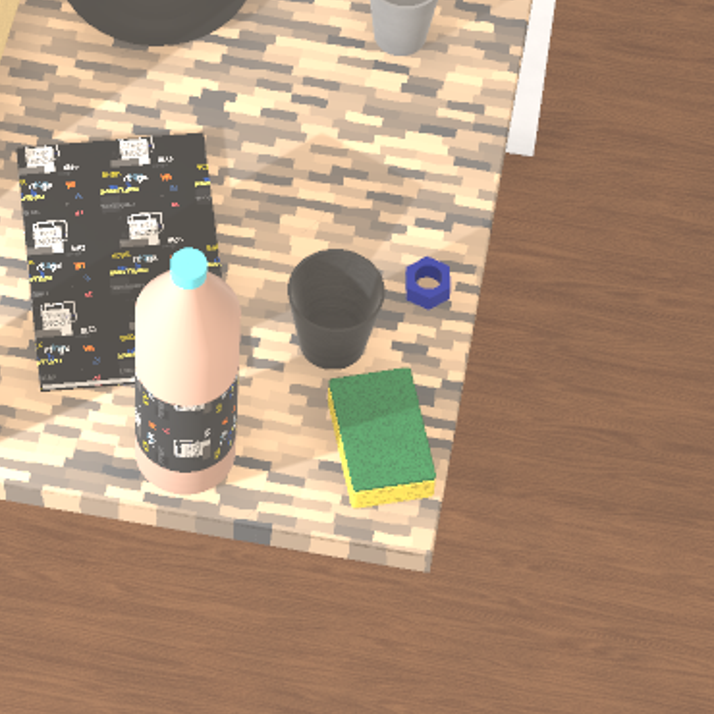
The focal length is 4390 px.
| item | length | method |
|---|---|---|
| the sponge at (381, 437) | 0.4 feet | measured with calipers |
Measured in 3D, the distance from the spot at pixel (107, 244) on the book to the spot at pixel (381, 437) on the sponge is 1.1 feet.
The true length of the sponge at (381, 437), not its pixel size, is 0.4 feet.
